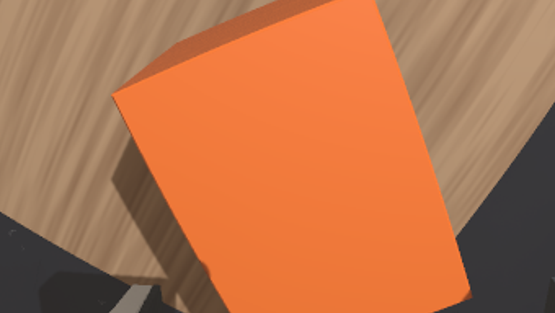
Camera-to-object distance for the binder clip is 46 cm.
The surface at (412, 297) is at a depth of 16 cm.
